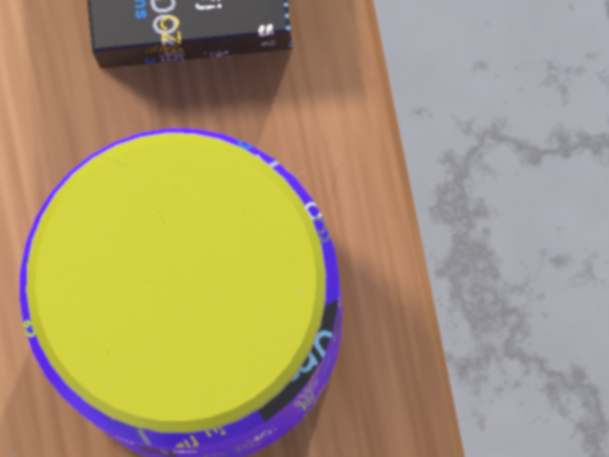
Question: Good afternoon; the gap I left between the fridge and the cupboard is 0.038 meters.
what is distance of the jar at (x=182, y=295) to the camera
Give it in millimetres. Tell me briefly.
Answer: Relative to the camera, the jar at (x=182, y=295) sits at a depth of 1100 mm.

